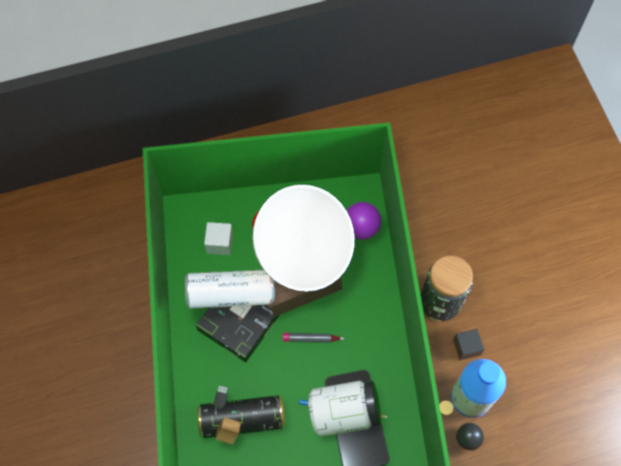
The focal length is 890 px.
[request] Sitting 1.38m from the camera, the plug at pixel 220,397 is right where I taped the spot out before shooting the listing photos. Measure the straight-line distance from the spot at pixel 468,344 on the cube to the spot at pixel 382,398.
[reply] 0.16m
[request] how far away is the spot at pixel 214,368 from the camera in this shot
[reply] 1.46m
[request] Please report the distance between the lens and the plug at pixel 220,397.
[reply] 1.38m
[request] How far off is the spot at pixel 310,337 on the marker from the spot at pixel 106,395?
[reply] 0.35m
